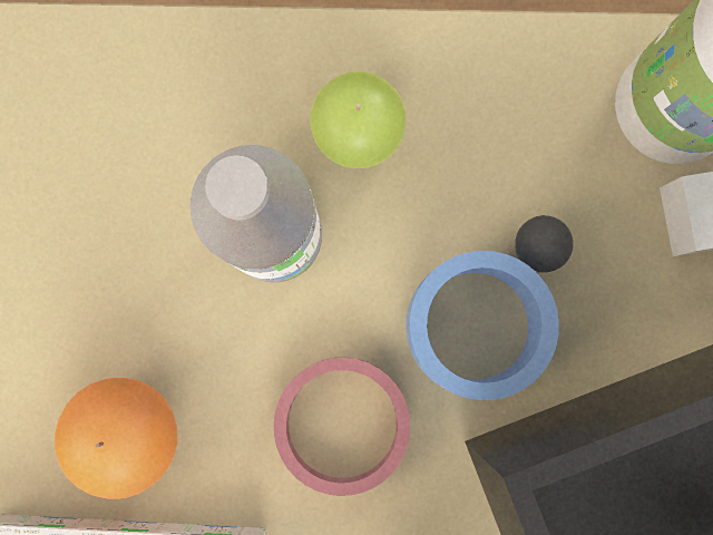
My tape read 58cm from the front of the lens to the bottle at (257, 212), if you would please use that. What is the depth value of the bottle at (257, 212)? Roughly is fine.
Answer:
The range from the camera to the bottle at (257, 212) is 58cm.
